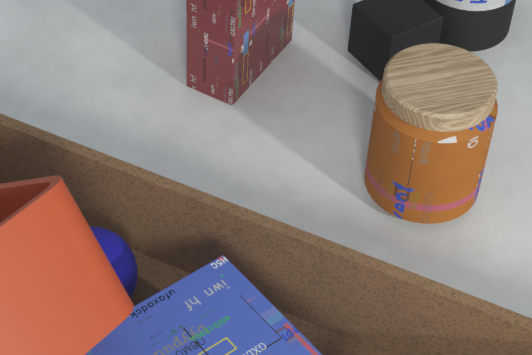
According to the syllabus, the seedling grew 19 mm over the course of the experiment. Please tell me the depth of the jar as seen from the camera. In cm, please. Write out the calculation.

Actual size ≈ 7.6 cm
Edge pixels: (371, 124), (490, 141)
Apparent size = √((490 - 371)² + (141 - 124)²) = 120 px
Focal length ≈ 1250 px
Depth = focal length · actual size / apparent size = 1250 · 7.6 / 120 = 79.2 cm
